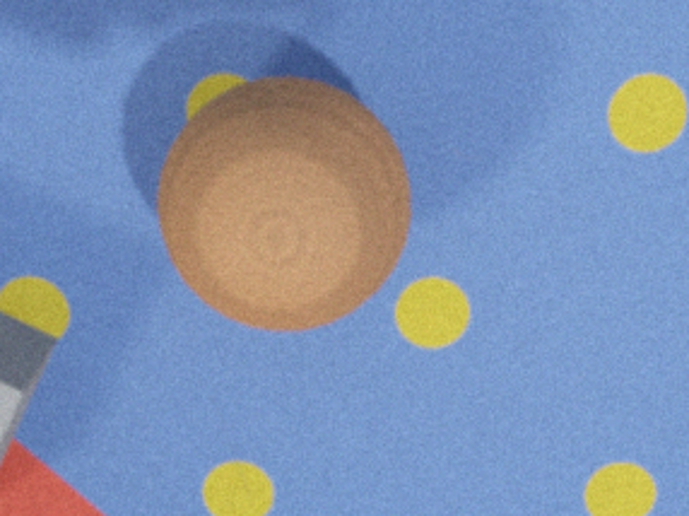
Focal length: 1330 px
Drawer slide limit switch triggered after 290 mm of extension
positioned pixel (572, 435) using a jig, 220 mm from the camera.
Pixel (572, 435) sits 220 mm from the camera.
